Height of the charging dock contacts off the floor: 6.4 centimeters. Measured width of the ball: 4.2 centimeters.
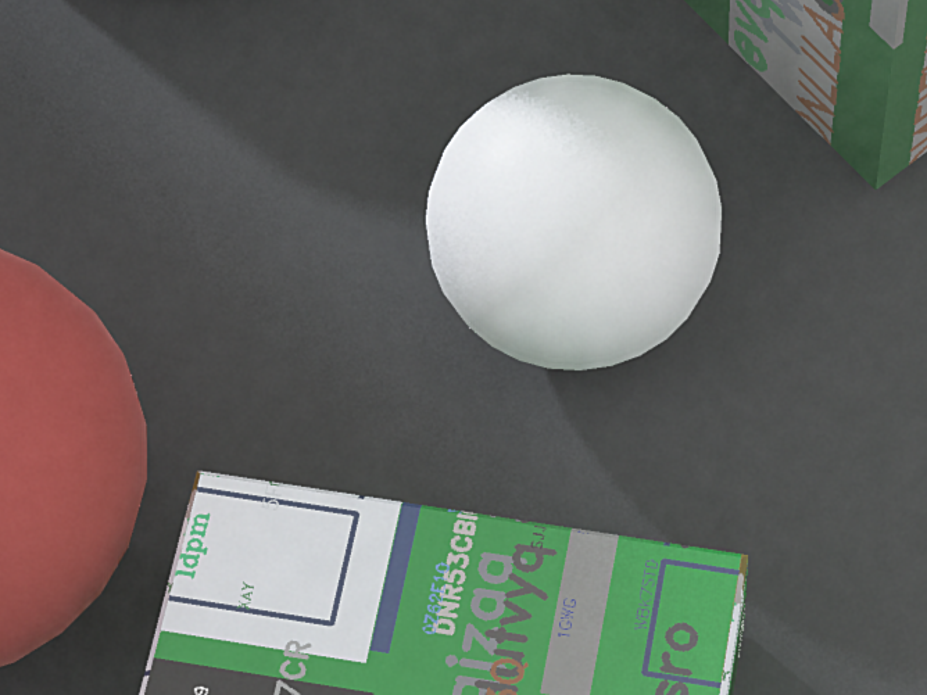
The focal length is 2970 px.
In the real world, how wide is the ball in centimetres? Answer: 4.2 centimeters
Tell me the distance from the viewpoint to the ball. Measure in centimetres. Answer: 41.1 centimeters
